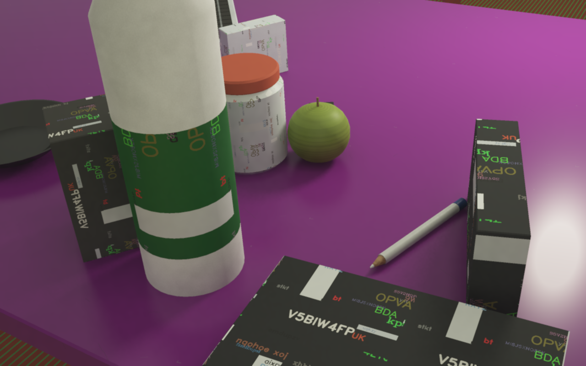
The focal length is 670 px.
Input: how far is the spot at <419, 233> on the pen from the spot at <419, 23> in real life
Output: approx 22.1 in
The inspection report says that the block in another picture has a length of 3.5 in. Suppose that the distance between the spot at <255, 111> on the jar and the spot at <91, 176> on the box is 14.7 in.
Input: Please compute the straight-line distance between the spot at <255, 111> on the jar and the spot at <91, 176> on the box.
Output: It's 14.7 in, as stated.
